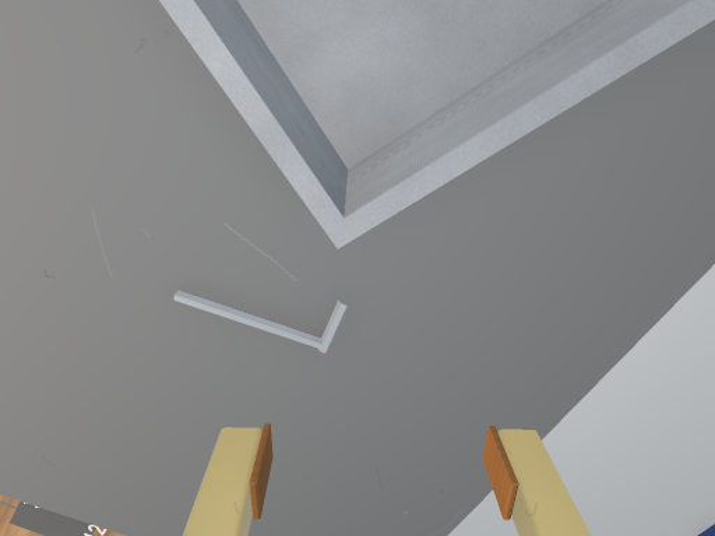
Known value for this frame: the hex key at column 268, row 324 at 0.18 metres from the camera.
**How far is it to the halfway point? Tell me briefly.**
That comes to 0.09 metres.

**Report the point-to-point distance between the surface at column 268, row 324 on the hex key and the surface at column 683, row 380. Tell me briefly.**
1.146 metres

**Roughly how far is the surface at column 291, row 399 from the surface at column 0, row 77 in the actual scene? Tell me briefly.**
Straight line: 0.161 metres.

